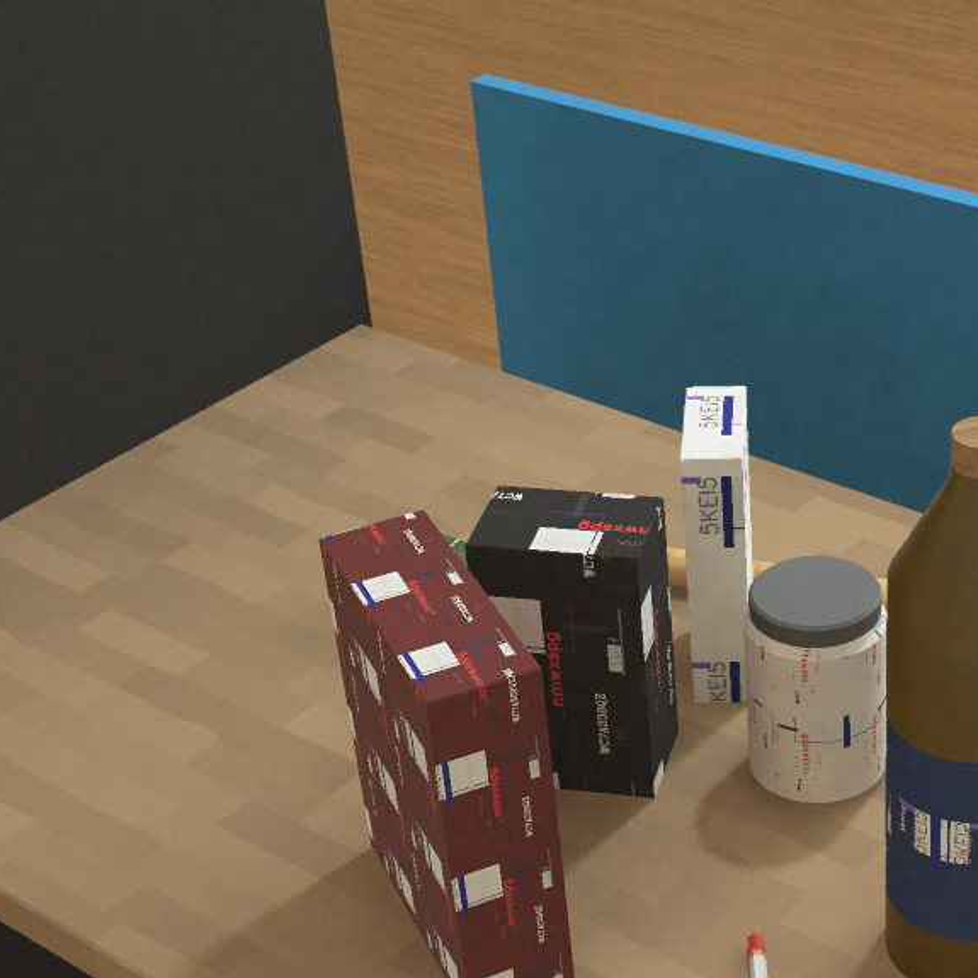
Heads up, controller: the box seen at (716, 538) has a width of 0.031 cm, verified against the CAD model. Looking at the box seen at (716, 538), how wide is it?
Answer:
0.031 cm can't be right. It looks like about 4 cm.
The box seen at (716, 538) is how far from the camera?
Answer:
about 126 cm
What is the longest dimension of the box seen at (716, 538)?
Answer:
about 19 cm
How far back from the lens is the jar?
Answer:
about 119 cm
